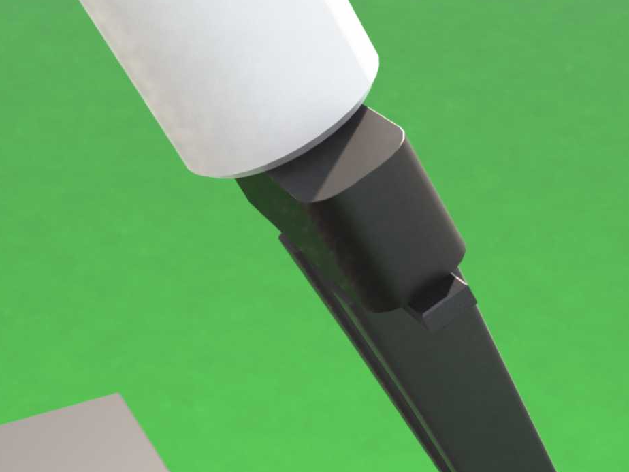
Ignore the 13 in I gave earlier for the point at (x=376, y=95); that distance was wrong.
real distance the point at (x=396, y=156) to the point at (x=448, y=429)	4 in
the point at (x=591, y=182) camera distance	112 in
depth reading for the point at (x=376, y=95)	124 in
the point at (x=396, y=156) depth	12 in
